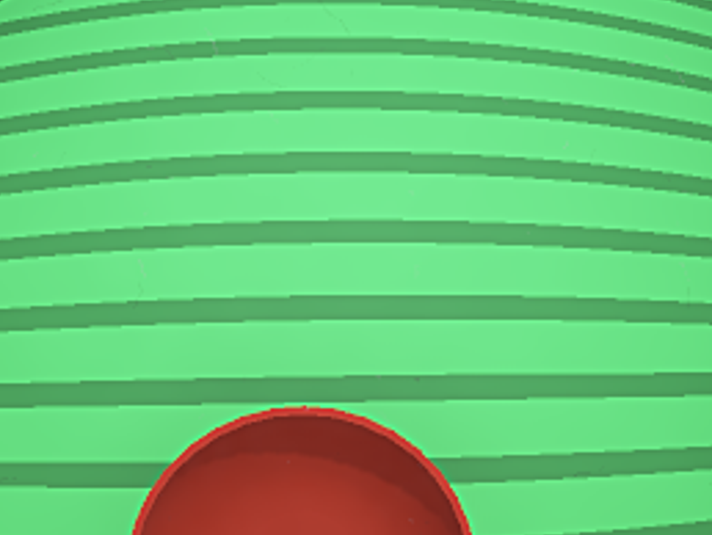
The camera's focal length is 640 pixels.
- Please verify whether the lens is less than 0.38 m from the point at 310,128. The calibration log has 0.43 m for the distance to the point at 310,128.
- no
